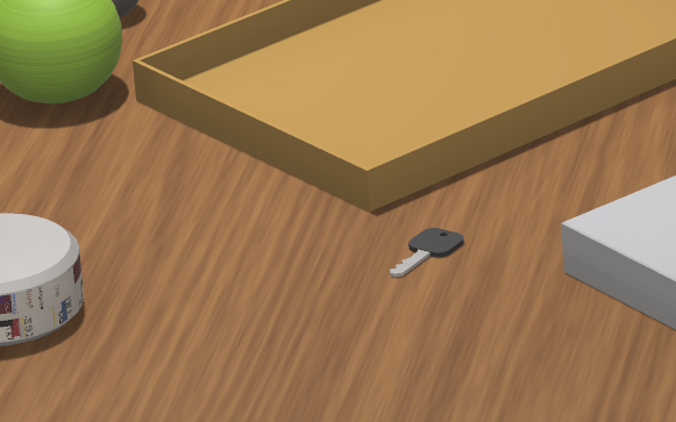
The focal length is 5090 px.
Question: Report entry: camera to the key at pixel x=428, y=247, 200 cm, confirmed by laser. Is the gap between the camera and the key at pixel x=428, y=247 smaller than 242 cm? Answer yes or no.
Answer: yes

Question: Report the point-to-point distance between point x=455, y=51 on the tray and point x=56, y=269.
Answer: Straight-line distance, point x=455, y=51 on the tray to point x=56, y=269: 28 cm.

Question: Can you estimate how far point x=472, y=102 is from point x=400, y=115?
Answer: The 3D distance between point x=400, y=115 and point x=472, y=102 comes to 3 cm.

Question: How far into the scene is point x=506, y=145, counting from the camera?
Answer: Along the camera's viewing axis, point x=506, y=145 is 207 cm out.

